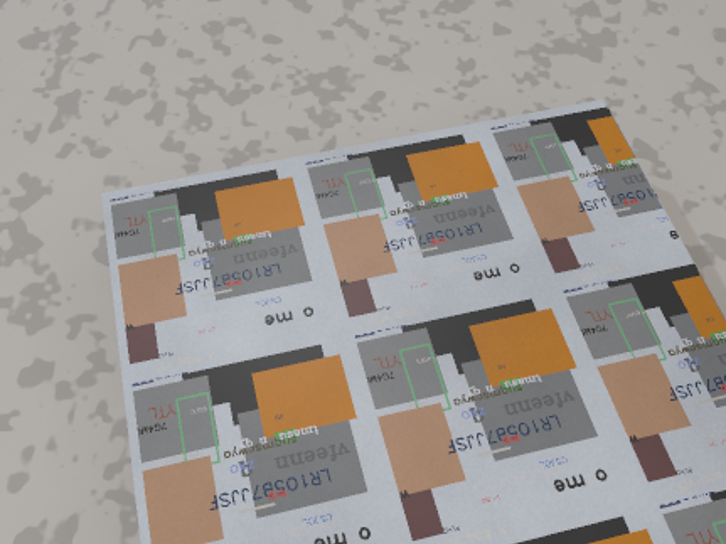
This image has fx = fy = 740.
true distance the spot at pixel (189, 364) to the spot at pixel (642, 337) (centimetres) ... 12.4
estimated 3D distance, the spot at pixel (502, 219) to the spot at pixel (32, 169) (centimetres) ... 16.5
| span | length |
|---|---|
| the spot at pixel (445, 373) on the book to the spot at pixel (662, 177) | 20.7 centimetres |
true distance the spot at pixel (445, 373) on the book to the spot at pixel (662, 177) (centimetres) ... 20.7
